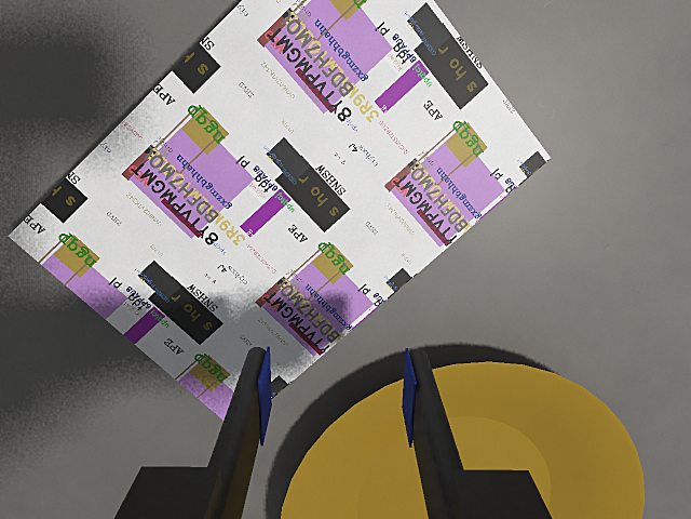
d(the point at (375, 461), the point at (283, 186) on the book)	16 centimetres.
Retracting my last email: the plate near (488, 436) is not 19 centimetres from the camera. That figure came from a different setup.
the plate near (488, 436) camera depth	27 centimetres.
